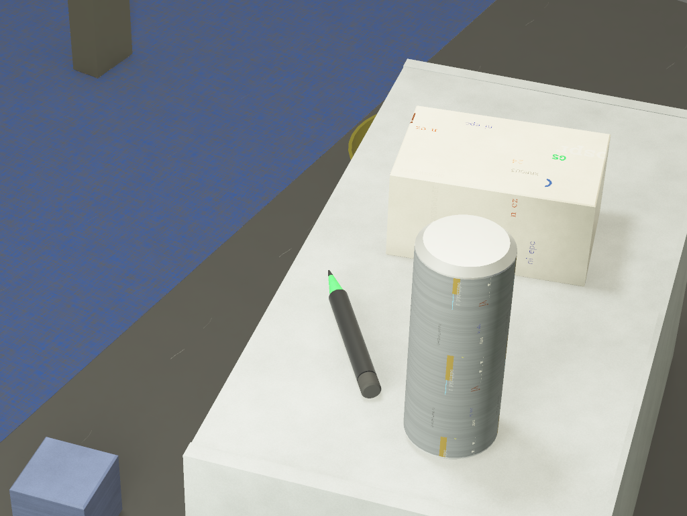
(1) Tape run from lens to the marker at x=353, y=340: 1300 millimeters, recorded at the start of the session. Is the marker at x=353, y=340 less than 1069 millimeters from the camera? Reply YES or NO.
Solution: NO.
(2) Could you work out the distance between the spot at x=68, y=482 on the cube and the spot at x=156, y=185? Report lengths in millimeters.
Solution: 2655
